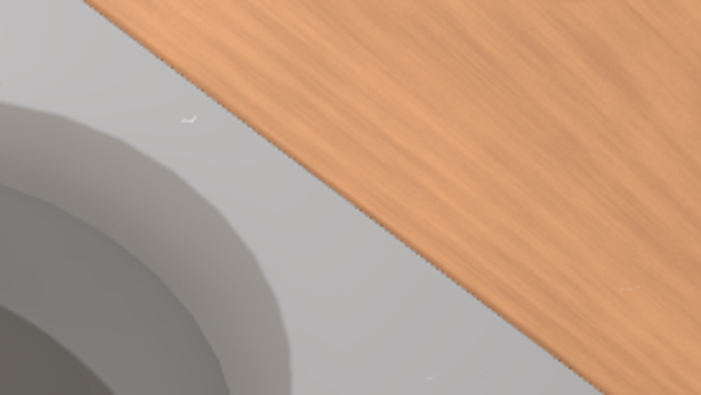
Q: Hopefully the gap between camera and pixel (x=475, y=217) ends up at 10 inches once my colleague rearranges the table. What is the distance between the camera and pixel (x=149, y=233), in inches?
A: Around 8.1 inches
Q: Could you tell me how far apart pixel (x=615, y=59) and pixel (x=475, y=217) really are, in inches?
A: Around 1.9 inches
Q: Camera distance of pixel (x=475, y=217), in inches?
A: Around 8.8 inches
